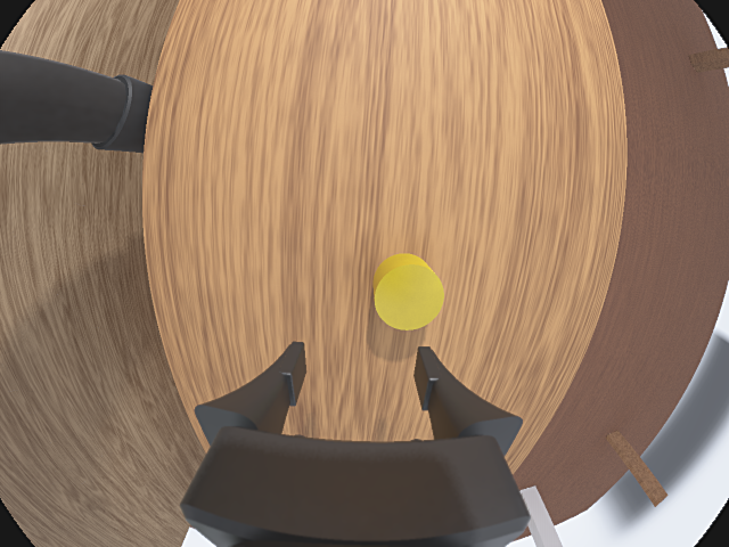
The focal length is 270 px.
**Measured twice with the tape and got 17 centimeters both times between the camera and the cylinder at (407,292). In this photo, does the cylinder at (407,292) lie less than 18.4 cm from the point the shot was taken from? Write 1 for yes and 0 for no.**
1

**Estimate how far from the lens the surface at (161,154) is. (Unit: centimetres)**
17 cm

